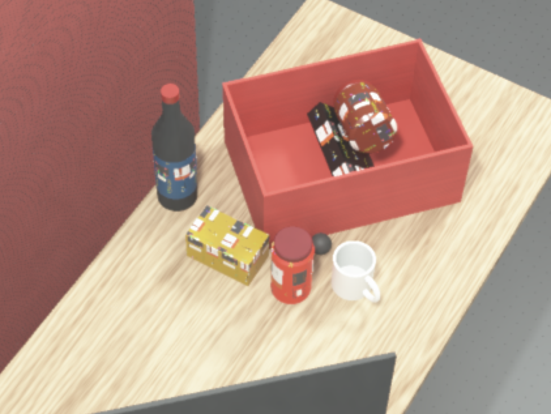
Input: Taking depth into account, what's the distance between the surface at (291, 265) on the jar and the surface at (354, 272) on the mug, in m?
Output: 0.18m.
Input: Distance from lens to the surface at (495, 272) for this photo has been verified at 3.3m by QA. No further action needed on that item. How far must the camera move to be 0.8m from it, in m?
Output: 2.5m.
